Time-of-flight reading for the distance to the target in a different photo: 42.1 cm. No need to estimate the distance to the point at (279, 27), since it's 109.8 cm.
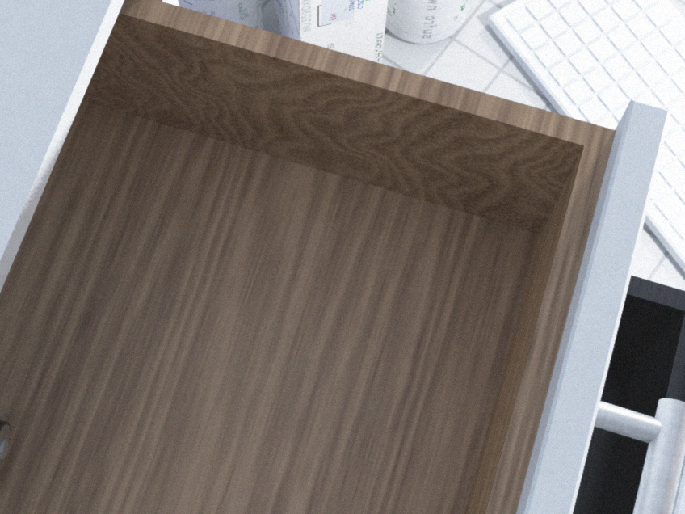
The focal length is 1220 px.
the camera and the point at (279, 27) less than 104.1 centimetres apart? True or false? False
